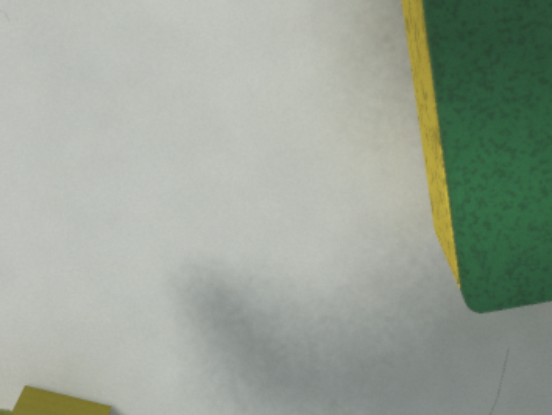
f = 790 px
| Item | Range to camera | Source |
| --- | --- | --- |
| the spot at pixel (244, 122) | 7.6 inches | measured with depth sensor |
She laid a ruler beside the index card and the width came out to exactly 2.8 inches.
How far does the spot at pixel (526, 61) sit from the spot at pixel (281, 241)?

3.2 inches.

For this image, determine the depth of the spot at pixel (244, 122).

7.6 inches.

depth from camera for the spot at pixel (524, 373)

8.7 inches.

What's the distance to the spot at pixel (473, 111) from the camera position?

5.9 inches.

